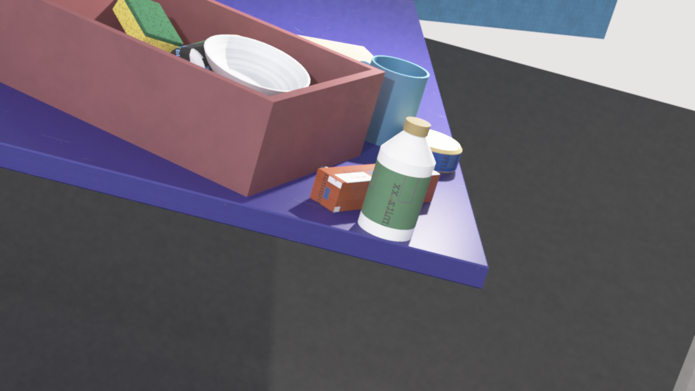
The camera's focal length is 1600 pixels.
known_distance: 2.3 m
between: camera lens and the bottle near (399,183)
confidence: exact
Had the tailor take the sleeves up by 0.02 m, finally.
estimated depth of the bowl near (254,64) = 2.57 m
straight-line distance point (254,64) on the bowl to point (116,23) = 0.33 m
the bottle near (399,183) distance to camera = 2.3 m
